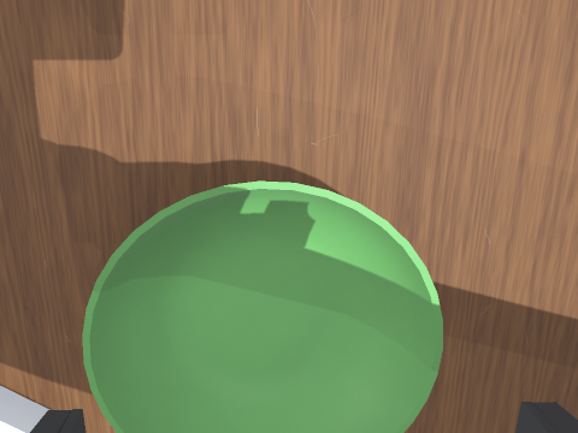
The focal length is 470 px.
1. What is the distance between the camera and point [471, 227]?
23 cm.
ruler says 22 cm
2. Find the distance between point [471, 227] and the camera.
22 cm.
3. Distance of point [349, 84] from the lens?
19.5 cm.
